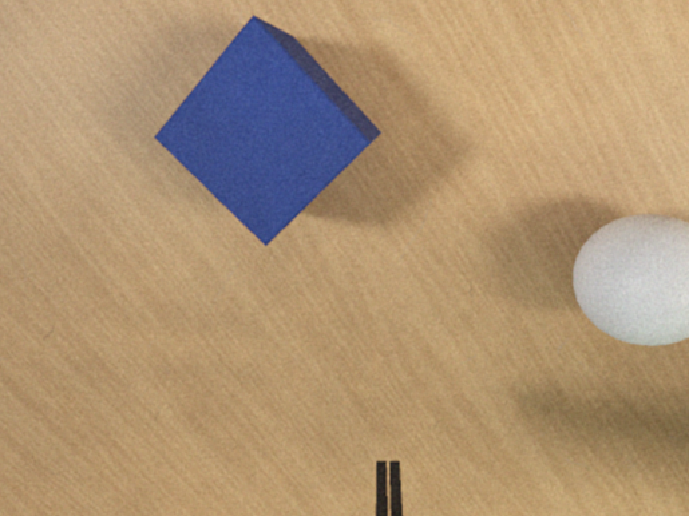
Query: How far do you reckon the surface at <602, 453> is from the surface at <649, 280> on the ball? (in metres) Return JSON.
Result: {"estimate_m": 0.105}
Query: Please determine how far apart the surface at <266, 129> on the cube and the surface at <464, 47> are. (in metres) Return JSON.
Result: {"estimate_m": 0.075}
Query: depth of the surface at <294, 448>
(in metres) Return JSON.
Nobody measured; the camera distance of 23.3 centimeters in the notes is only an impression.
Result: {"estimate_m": 0.219}
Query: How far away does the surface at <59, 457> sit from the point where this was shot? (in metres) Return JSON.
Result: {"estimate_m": 0.241}
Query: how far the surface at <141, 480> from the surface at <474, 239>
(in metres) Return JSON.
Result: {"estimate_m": 0.203}
